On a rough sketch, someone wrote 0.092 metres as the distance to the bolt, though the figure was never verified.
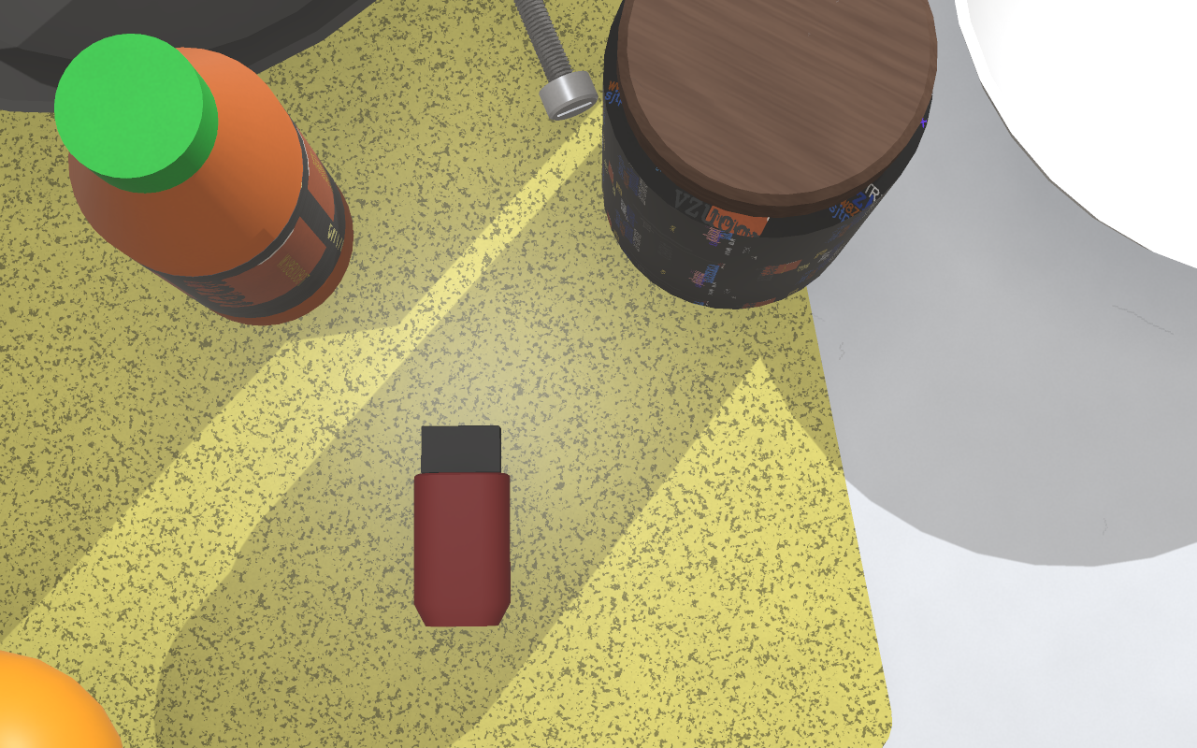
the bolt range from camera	0.436 metres
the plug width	0.026 metres
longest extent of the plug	0.054 metres
